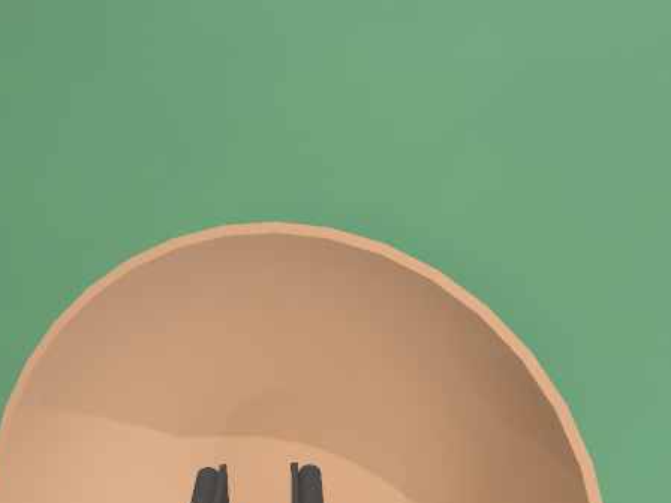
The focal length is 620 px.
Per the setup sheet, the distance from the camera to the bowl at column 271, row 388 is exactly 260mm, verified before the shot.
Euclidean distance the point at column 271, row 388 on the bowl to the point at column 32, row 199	148mm.
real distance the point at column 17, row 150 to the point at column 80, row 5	75mm.
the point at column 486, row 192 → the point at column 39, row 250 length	205mm.
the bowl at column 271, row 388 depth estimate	260mm.
